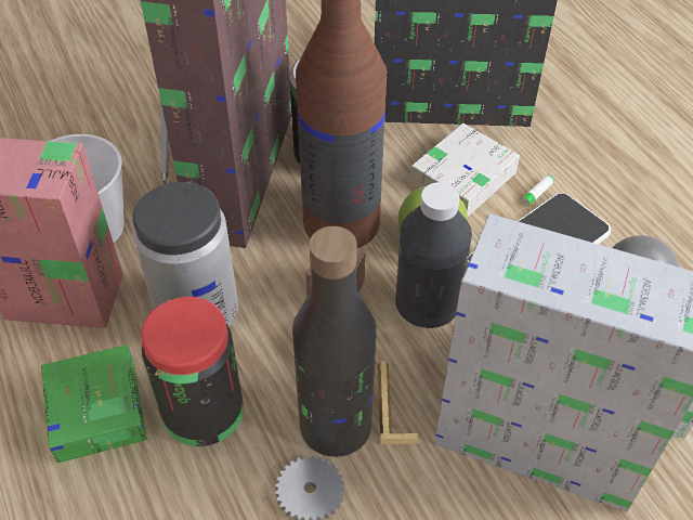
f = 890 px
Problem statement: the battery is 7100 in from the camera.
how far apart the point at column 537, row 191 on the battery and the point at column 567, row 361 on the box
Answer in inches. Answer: ~14 in
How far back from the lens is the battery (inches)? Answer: 7100 in can't be right. It looks like about 35 in.
